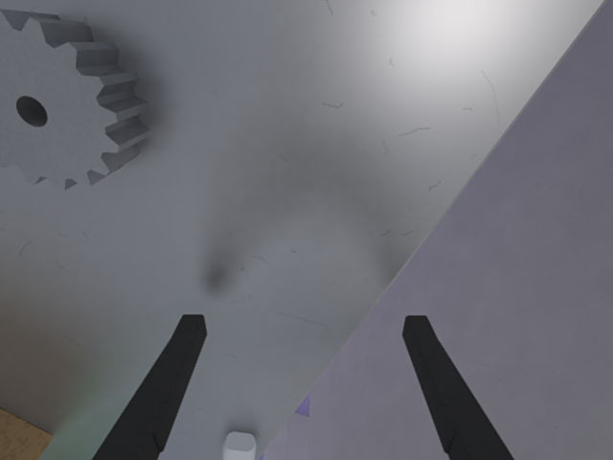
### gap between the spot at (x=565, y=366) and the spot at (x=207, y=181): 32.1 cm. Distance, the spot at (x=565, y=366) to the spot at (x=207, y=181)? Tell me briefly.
A string stretched from the spot at (x=565, y=366) to the spot at (x=207, y=181) would measure 32.1 cm.

